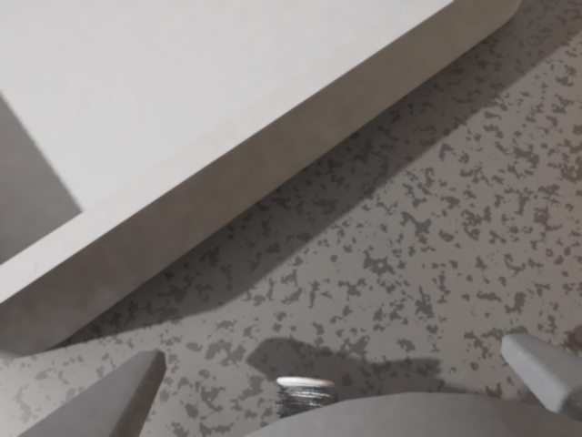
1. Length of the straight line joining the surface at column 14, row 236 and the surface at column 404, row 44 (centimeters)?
Approximately 12.6 cm.
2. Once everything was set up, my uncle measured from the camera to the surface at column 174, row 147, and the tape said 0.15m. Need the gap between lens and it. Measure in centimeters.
The answer is 15 cm.
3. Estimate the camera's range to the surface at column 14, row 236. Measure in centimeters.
The camera is 13.7 cm from the surface at column 14, row 236.
